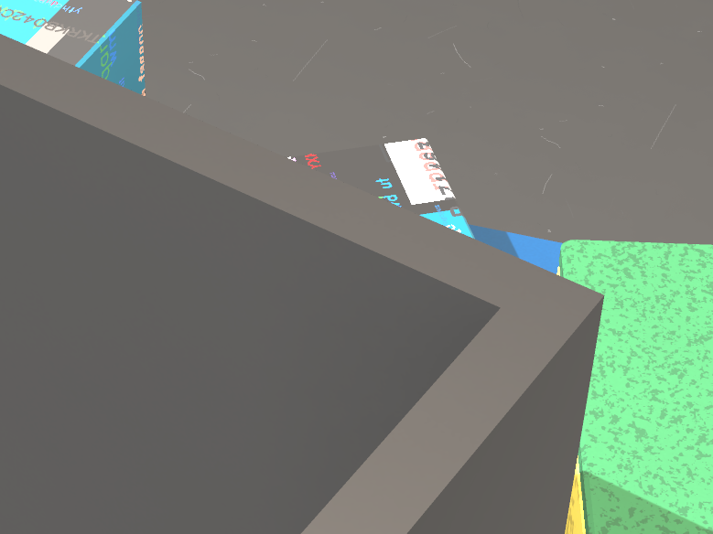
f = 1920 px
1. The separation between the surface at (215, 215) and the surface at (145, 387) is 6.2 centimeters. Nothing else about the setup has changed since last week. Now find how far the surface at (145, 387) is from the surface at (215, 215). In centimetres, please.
6.2
